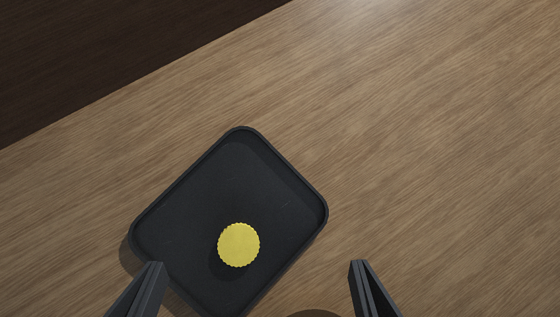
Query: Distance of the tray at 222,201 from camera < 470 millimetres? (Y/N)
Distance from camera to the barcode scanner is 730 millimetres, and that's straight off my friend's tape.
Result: Y
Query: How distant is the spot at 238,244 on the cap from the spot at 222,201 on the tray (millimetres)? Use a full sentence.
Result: The direct distance between the spot at 222,201 on the tray and the spot at 238,244 on the cap works out to 61 millimetres.
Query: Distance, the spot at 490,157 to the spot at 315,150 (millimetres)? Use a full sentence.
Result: Measured in 3D, the distance from the spot at 490,157 to the spot at 315,150 is 285 millimetres.
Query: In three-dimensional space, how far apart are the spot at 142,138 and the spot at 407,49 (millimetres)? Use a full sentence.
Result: The vector from the spot at 142,138 to the spot at 407,49 has a length of 405 millimetres.
